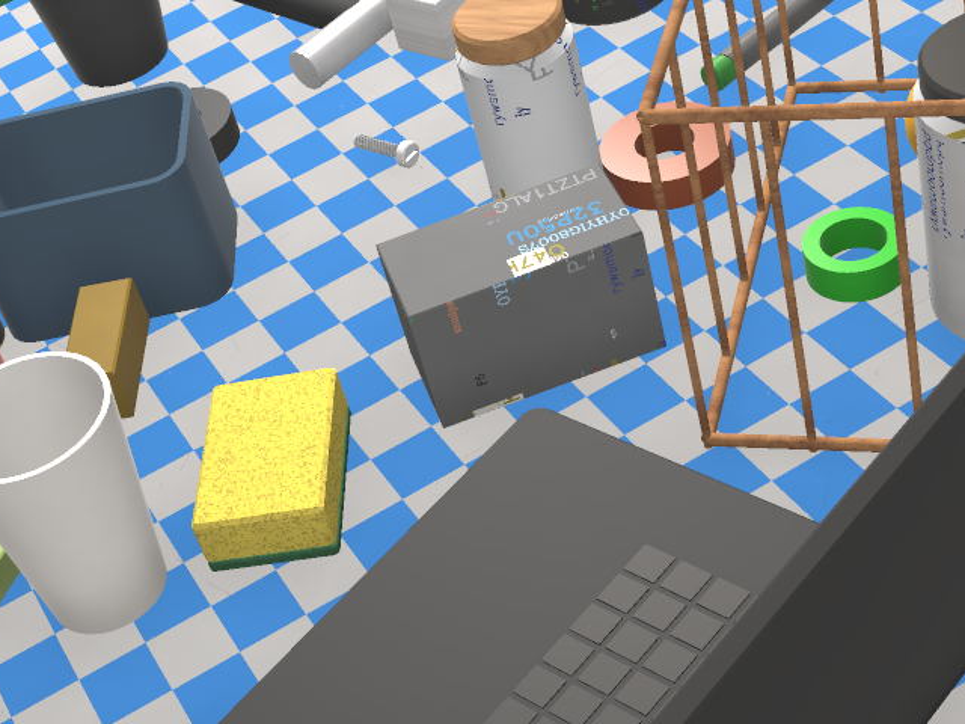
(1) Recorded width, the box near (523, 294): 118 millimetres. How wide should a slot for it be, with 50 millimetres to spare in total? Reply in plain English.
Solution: That comes to 168 millimetres.
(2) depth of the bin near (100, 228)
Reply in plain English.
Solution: The depth is 1025 millimetres.
